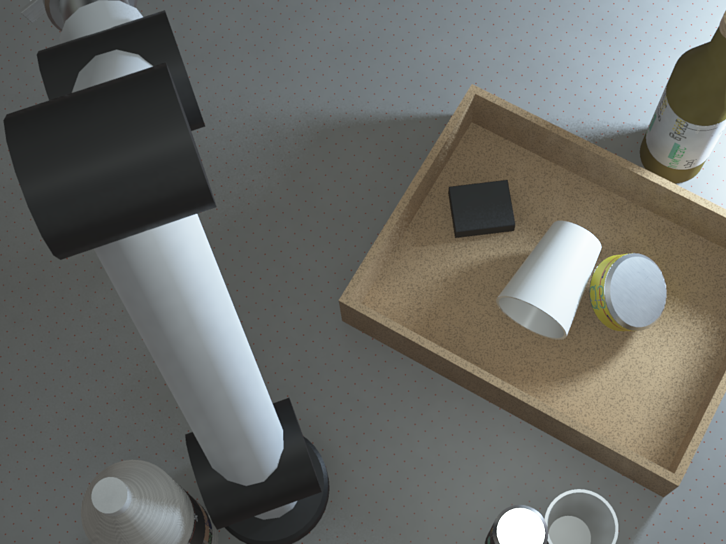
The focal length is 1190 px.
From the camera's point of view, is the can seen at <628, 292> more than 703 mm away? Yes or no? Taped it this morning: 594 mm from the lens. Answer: No
